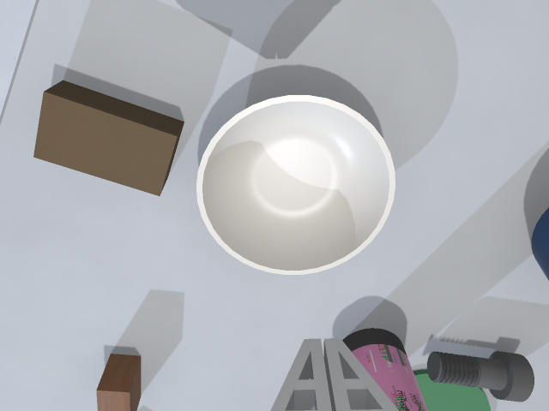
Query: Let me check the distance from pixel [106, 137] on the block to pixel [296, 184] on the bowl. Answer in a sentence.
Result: As the crow flies, pixel [106, 137] on the block to pixel [296, 184] on the bowl is 101 millimeters.
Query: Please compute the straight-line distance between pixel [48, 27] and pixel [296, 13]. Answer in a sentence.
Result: Measured point to point, pixel [48, 27] and pixel [296, 13] are 119 millimeters apart.
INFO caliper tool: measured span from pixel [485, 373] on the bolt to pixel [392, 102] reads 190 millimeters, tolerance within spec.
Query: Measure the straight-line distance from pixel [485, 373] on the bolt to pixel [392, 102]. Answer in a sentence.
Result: Between pixel [485, 373] on the bolt and pixel [392, 102], the distance is 190 millimeters.
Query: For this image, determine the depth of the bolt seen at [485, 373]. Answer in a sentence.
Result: The distance between the lens and the bolt seen at [485, 373] is 307 millimeters.
